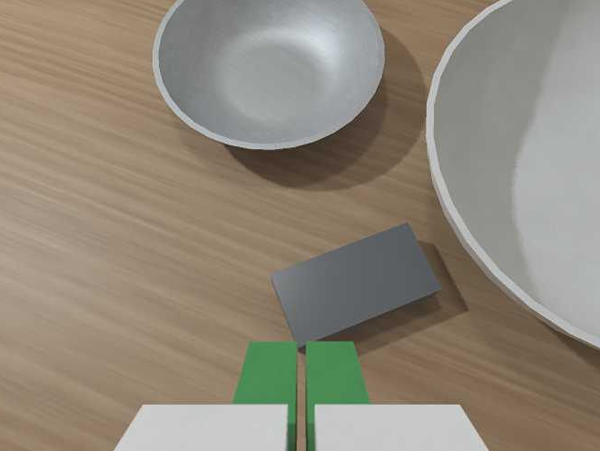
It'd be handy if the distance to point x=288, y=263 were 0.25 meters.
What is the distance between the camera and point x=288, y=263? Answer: Approximately 0.221 meters.
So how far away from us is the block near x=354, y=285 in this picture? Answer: Estimated at 0.198 meters.
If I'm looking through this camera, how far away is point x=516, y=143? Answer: It's about 0.24 meters away.
